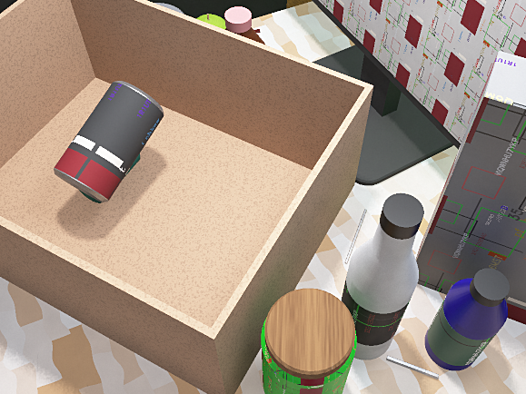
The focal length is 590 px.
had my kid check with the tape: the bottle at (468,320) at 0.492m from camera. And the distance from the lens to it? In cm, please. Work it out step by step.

Distance from the camera = 49.2 cm (given)
So the depth is 49.2 cm.
